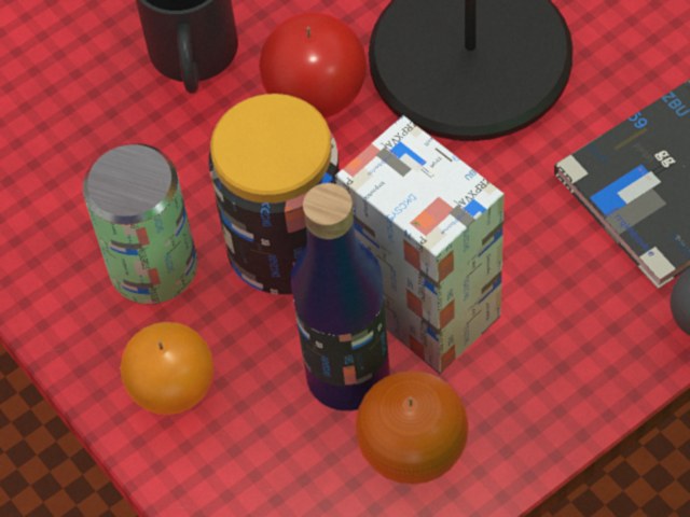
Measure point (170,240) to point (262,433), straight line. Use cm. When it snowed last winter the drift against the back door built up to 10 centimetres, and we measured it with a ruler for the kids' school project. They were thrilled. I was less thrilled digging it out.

15

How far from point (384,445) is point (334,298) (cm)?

12

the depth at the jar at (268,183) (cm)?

133

